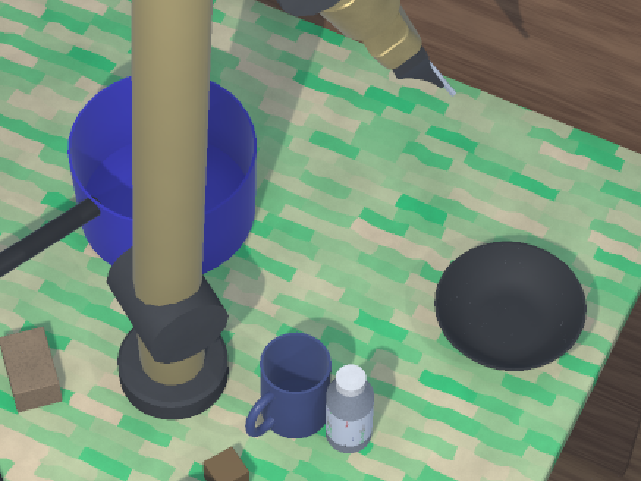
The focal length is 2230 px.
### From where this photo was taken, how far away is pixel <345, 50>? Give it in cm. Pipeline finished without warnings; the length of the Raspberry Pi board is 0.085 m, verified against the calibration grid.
258 cm

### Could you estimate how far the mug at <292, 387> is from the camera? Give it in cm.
233 cm

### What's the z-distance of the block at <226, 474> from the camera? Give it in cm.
224 cm

